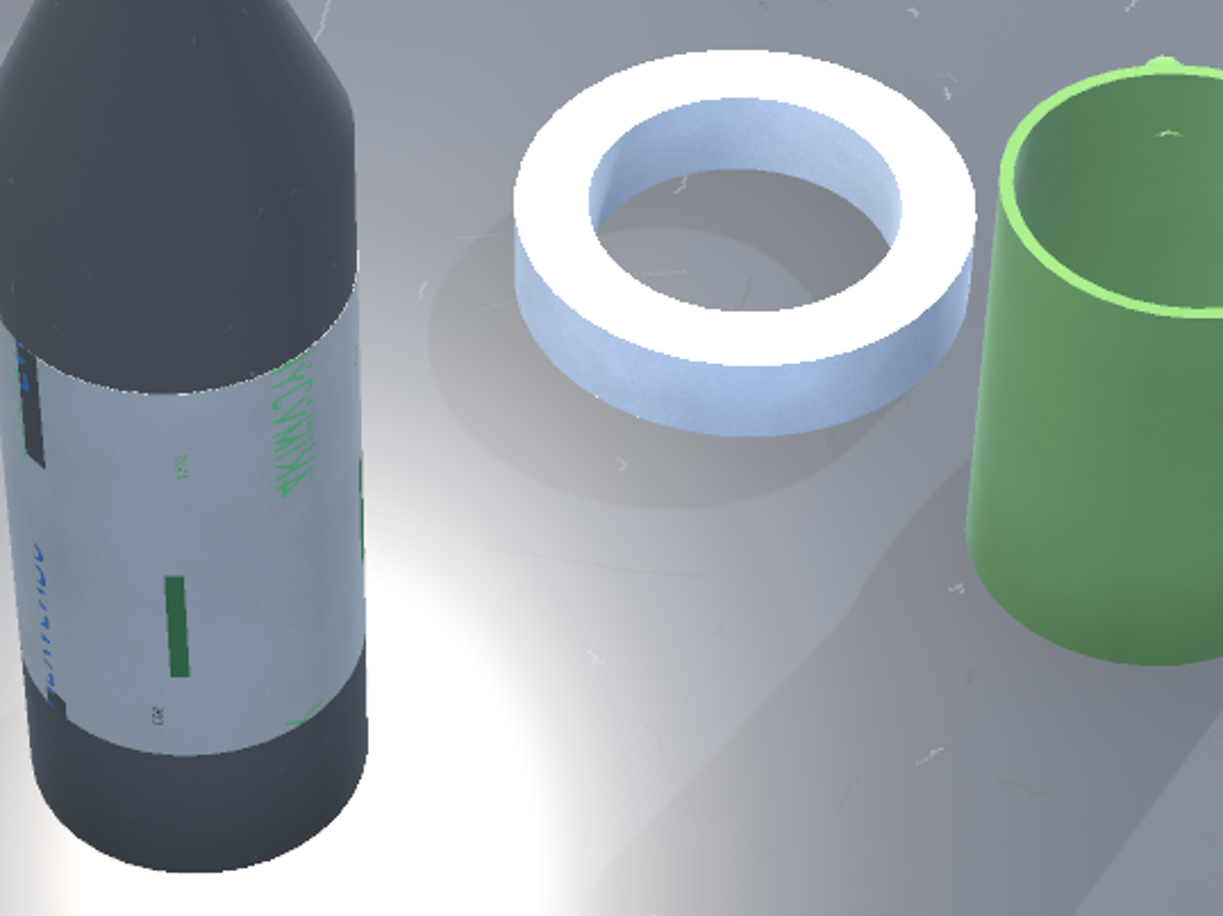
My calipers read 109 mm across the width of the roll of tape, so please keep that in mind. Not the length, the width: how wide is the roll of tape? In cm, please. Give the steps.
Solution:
Physical size: about 10.9 cm, as given
There's nothing to calculate: the width is 10.9 cm.
